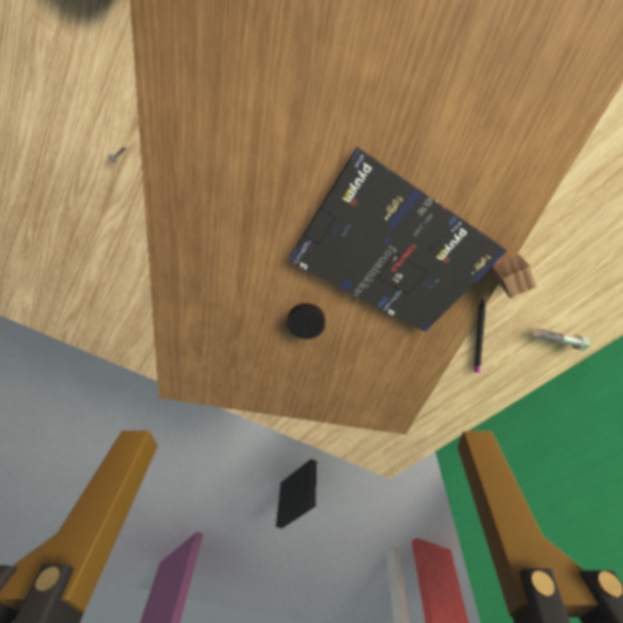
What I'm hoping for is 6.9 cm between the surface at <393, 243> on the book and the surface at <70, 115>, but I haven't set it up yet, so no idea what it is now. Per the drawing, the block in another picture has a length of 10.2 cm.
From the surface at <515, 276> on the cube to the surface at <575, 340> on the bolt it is 16 cm.
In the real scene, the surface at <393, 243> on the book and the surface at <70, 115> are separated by 32.5 cm, point to point.
